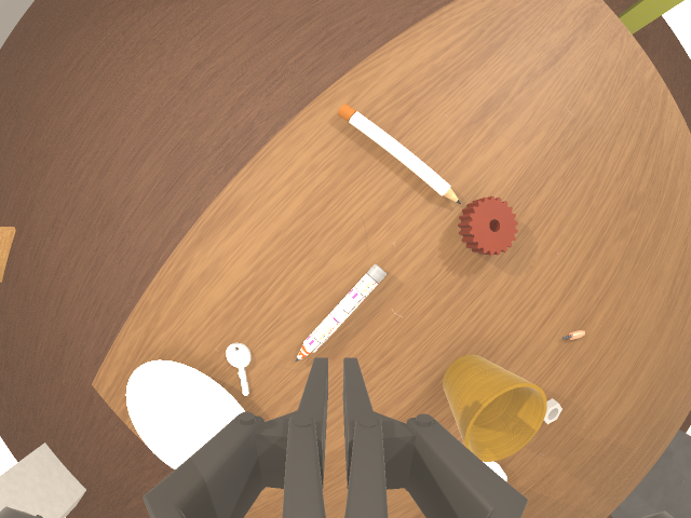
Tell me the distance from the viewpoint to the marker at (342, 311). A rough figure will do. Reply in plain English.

The marker at (342, 311) sits 23 centimetres from the camera.

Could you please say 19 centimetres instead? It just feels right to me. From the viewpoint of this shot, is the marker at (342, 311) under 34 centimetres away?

Yes.

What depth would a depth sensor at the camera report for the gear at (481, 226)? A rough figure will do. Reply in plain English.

Measured from the camera, the gear at (481, 226) is 22 centimetres away.

